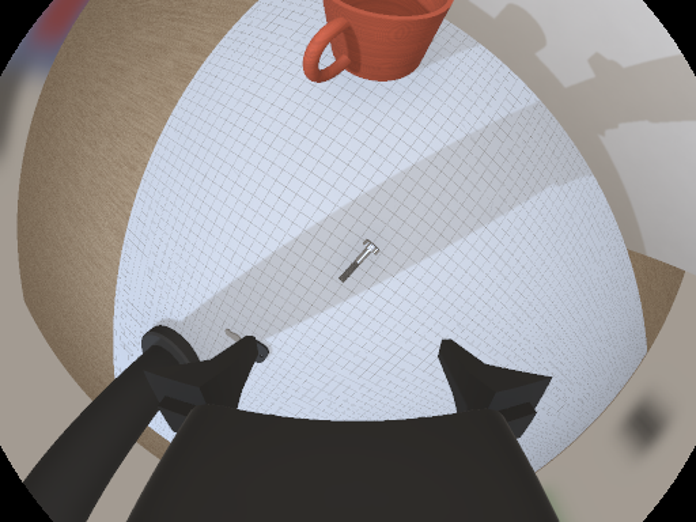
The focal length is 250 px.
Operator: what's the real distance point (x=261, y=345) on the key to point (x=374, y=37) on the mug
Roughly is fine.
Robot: 27 centimeters
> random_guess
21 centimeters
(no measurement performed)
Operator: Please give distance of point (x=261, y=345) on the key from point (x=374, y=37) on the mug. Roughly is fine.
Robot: 27 centimeters
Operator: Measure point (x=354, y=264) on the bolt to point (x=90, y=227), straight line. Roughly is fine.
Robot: 223 centimeters
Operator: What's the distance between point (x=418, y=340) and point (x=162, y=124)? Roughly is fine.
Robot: 160 centimeters
